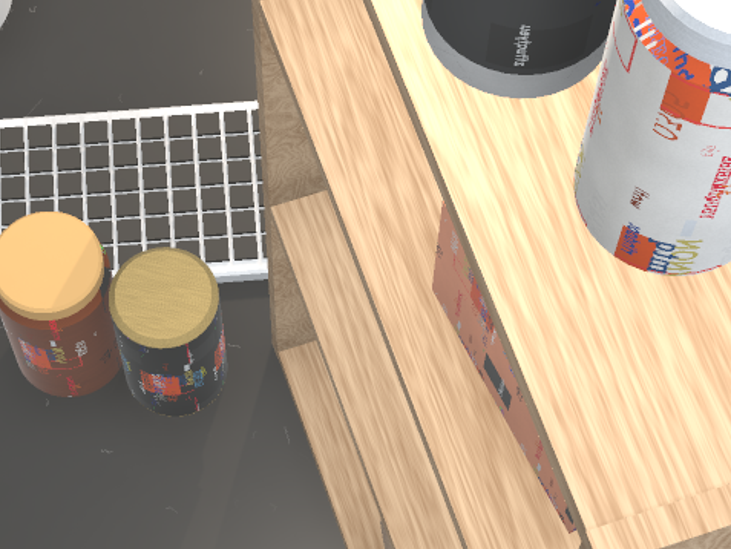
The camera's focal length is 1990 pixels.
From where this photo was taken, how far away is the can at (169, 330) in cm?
117.5
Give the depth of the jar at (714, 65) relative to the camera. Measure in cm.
50.8
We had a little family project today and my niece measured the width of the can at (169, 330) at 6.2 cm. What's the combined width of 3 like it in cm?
18.6
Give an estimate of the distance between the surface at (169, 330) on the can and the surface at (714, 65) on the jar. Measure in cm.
69.6
